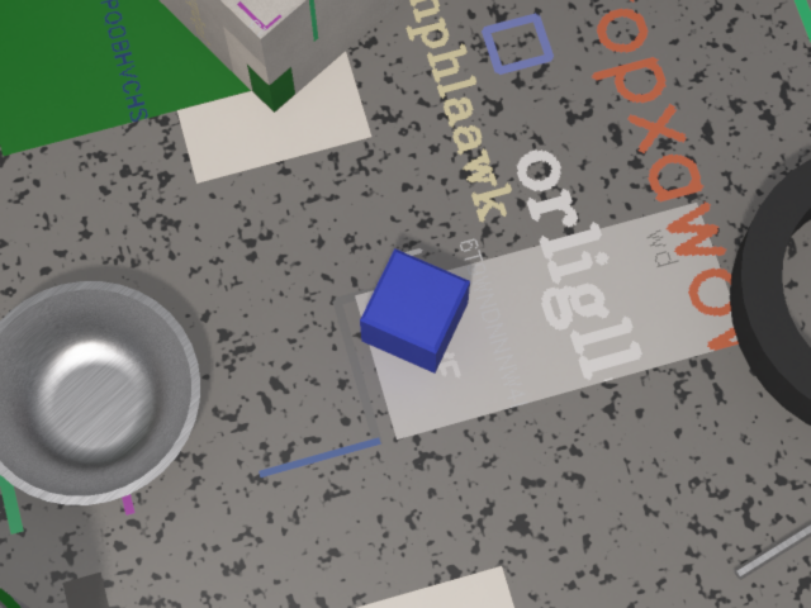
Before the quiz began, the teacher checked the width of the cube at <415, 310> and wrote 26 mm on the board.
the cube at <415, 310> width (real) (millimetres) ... 26
